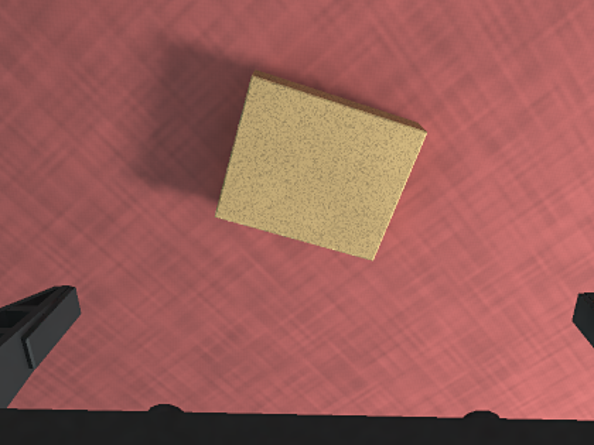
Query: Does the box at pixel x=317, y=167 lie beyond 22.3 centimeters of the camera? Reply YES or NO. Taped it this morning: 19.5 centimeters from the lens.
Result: NO
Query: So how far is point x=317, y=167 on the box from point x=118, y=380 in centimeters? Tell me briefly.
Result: Straight line: 16.1 centimeters.
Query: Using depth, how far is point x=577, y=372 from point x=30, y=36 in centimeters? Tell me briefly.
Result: Straight line: 30.2 centimeters.
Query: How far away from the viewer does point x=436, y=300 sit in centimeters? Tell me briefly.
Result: 24.1 centimeters.
